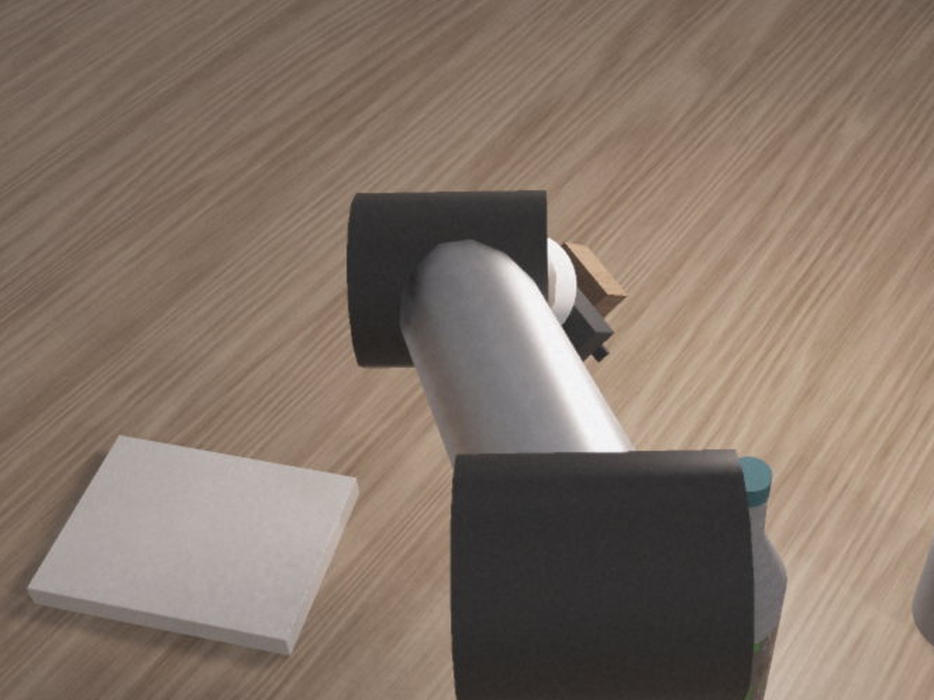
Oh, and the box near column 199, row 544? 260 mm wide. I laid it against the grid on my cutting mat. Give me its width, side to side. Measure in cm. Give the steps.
Actual size ≈ 26.0 cm (as stated)
So the width is 26.0 cm.
